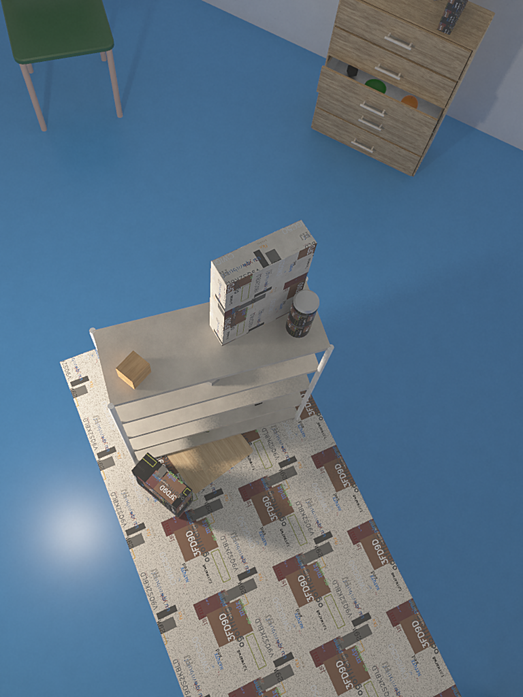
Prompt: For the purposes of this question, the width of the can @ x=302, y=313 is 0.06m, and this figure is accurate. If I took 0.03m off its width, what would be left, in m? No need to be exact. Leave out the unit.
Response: 0.03

